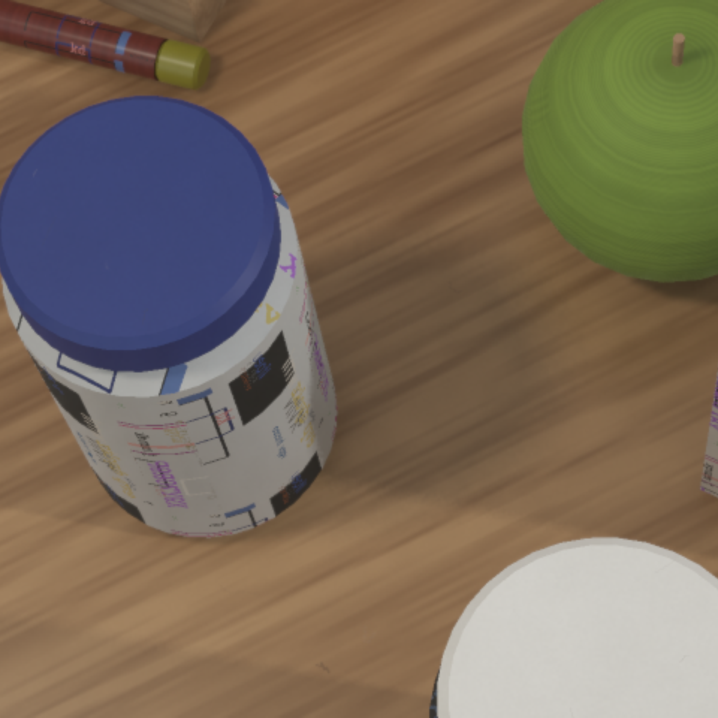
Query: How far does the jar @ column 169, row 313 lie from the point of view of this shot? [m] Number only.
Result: 0.44
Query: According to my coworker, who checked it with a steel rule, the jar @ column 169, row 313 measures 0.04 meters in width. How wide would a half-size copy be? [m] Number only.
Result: 0.02
